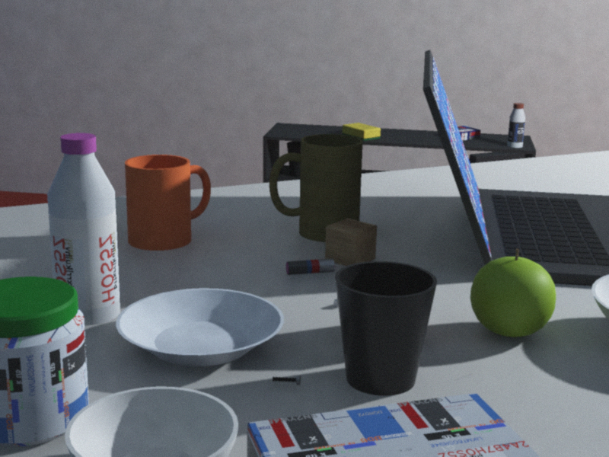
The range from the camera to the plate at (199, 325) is 80.8 cm.
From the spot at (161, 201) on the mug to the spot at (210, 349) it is 28 cm.
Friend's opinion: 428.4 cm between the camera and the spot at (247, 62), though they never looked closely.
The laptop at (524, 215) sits 112.9 cm from the camera.
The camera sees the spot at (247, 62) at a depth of 430.8 cm.
